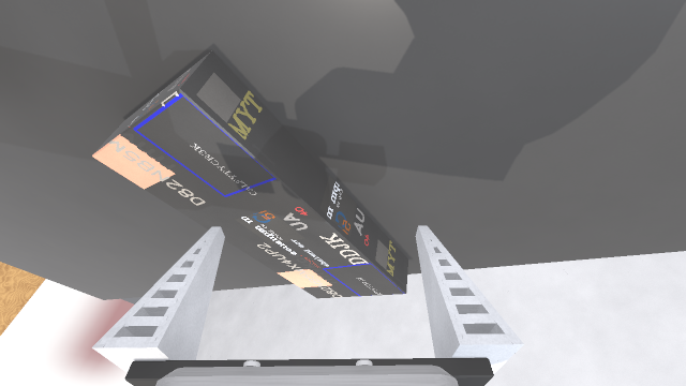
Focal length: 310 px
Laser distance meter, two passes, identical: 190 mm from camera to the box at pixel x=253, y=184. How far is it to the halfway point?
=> 95 mm
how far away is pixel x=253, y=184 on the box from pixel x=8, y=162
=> approximately 291 mm
